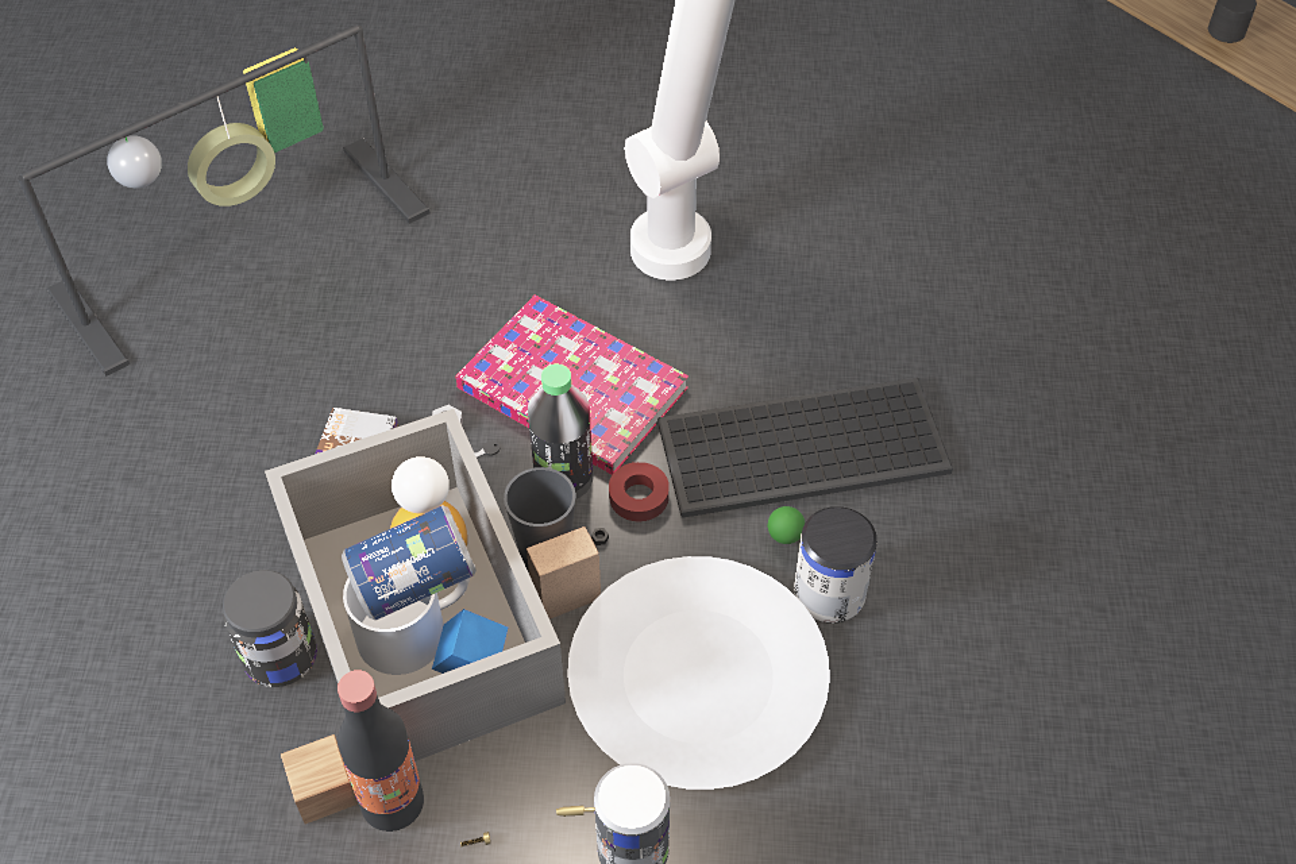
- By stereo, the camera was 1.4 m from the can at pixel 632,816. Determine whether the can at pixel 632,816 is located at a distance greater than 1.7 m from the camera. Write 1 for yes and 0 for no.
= 0
